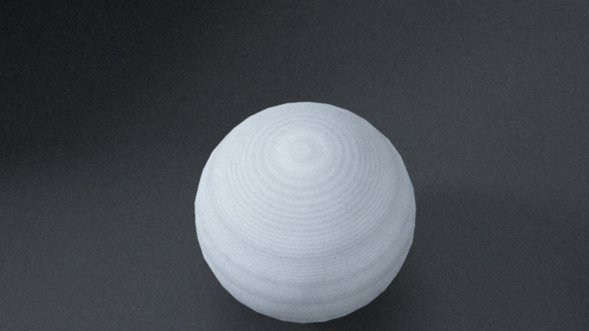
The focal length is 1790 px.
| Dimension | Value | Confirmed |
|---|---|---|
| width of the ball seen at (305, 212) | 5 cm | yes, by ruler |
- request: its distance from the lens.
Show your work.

Physical span ≈ 5.0 cm, as given
Edge pixels: (195, 212), (415, 212)
Apparent span = 415 − 195 = 220 px
Distance from the camera = focal length × physical span / apparent span = 1790 × 5.0 / 220 = 40.7 cm
